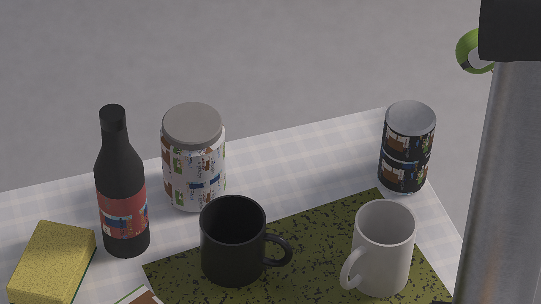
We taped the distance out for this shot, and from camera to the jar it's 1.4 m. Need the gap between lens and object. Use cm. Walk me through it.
Depth ≈ 140.0 cm, as given
There's nothing to calculate: the depth is 140.0 cm.
